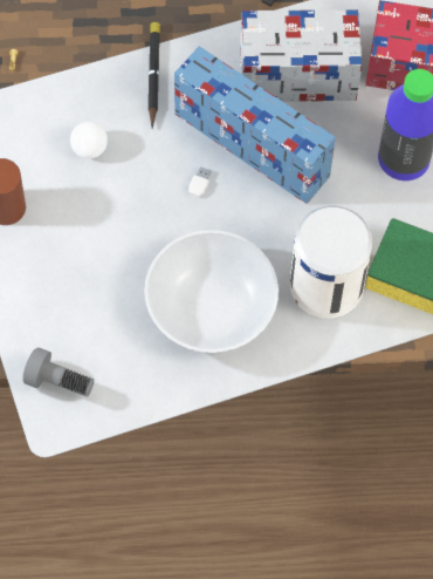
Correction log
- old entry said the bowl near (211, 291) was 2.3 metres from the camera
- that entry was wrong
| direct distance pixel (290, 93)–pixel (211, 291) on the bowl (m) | 0.24 |
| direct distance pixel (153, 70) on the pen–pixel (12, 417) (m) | 0.69 |
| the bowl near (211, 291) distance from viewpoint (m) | 1.9 |
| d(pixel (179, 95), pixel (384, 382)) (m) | 0.74 |
